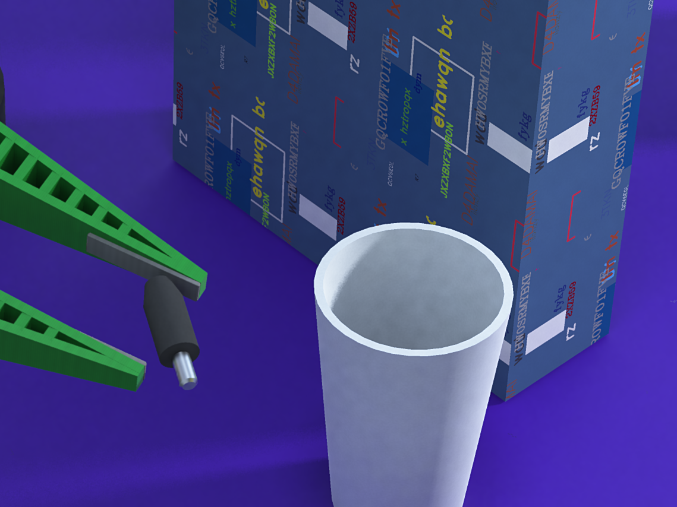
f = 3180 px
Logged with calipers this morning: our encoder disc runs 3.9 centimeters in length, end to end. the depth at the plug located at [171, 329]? The depth of the plug located at [171, 329] is 89.8 centimeters.
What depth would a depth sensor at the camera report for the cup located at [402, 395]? The cup located at [402, 395] is at a depth of 102.8 centimeters.
